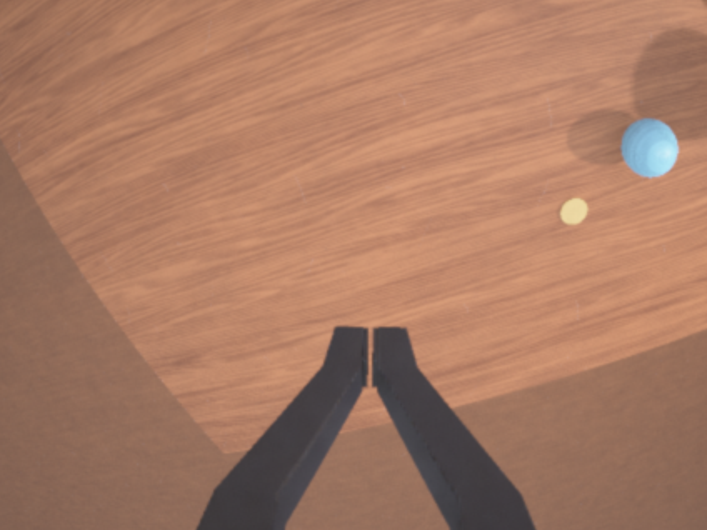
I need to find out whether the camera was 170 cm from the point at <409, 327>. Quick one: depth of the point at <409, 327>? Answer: Approx. 39.8 cm
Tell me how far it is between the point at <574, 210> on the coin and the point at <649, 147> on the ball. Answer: Approx. 7.8 cm
